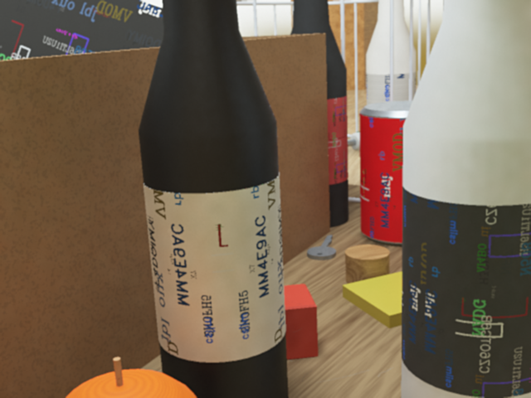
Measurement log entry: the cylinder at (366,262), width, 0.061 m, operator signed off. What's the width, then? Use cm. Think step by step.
Physical span ≈ 6.1 cm, as given
So the width is 6.1 cm.
